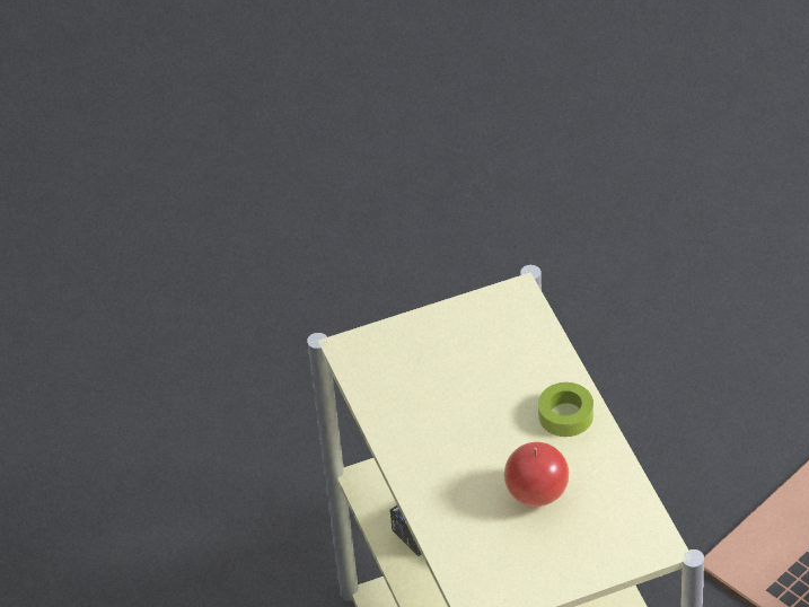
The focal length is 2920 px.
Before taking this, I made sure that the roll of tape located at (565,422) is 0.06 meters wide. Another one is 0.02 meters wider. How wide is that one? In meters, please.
That would be 0.08 meters.

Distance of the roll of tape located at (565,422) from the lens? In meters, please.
3.22 meters from the camera.

